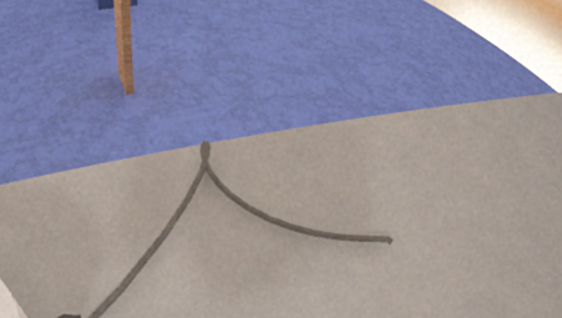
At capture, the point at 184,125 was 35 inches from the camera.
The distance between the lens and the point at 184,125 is 35 inches.
